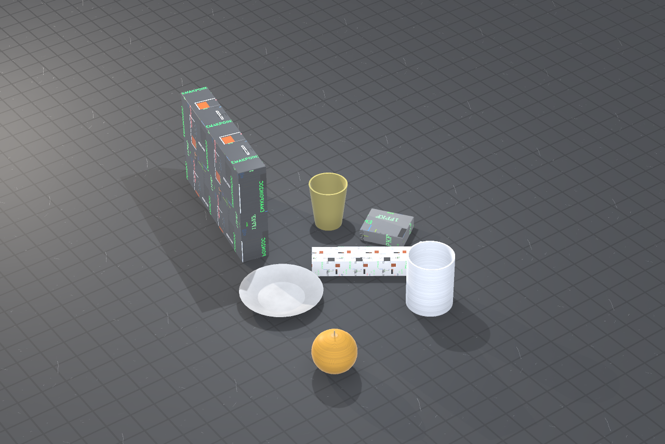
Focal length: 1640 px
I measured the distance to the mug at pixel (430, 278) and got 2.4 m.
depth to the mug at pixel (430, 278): 2.4 m
